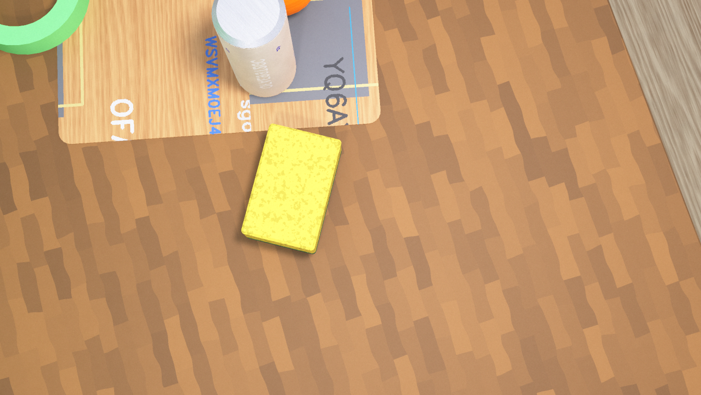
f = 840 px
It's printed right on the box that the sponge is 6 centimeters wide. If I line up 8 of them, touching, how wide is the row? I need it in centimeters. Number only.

48

